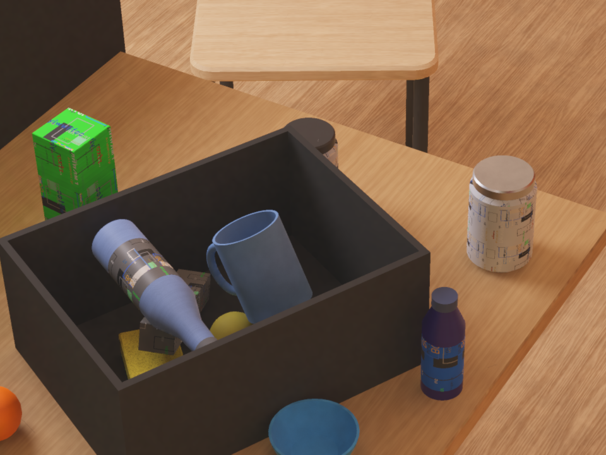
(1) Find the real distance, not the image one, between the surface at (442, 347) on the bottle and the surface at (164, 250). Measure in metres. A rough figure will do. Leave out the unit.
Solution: 0.4
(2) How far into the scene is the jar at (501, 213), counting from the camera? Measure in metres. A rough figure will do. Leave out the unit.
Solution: 2.2
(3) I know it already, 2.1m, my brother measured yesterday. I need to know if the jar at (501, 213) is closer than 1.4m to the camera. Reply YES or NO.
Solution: NO.
